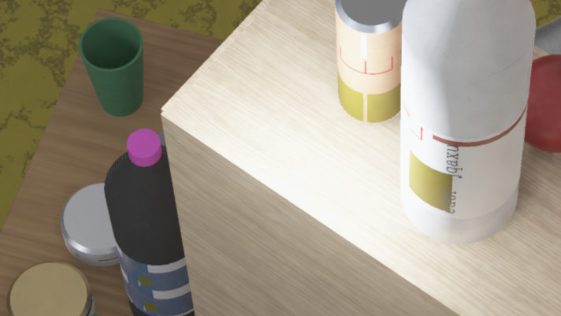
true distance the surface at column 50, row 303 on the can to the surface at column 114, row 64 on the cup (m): 0.29
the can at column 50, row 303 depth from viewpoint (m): 2.19
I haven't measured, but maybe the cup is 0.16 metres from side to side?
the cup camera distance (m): 2.34
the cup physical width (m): 0.06
